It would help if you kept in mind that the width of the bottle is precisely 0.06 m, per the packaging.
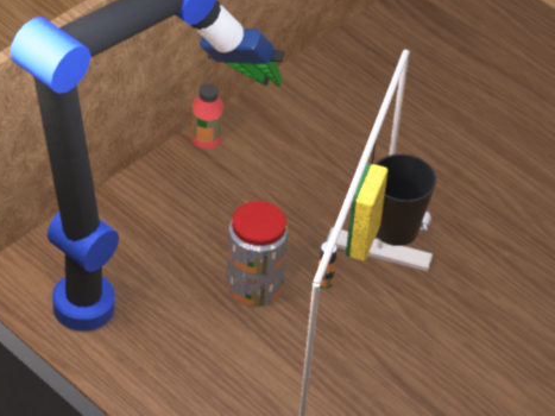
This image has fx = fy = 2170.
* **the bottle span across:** 0.06 m
